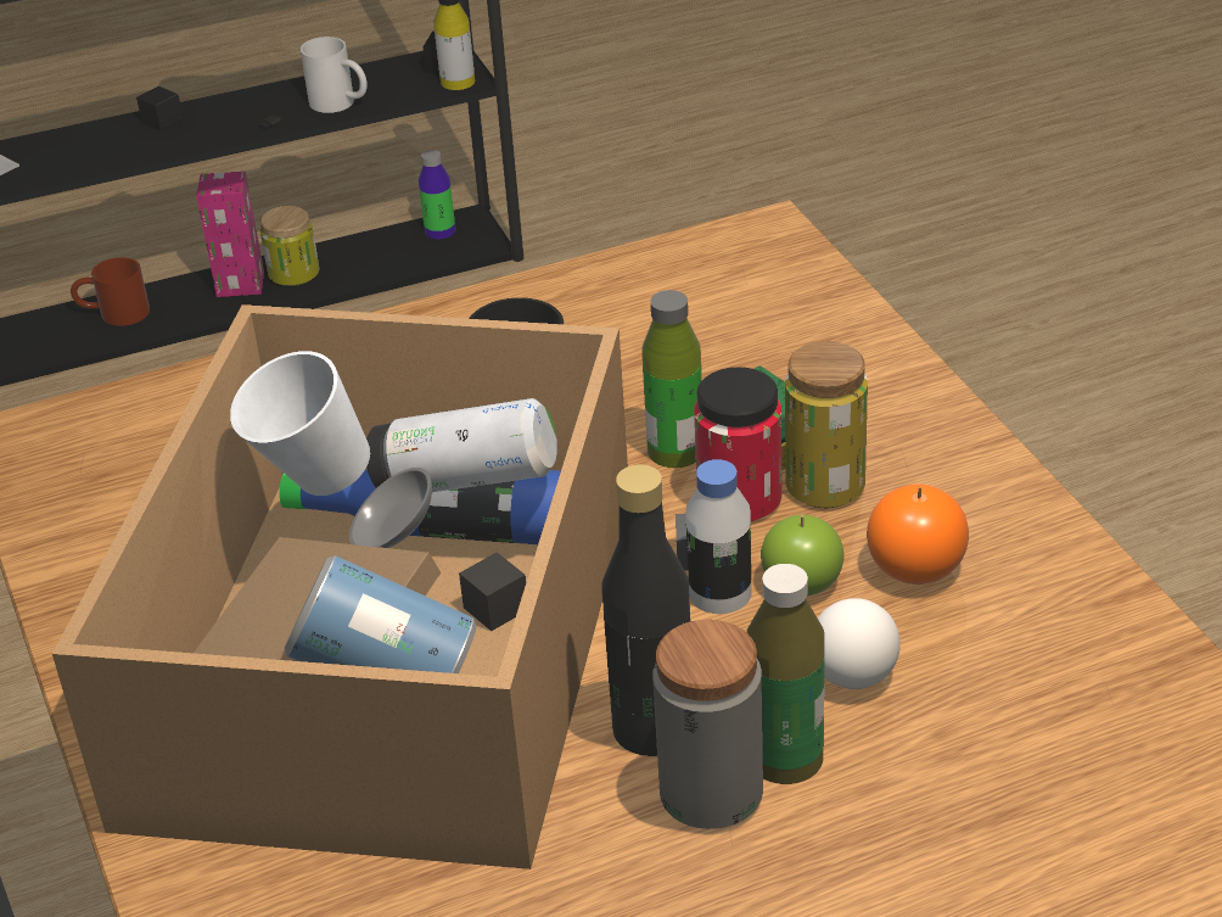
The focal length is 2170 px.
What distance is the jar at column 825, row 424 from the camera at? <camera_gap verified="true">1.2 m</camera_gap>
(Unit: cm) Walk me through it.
Distance ≈ 120.0 cm (your figure)
There's nothing to calculate: the depth is 120.0 cm.
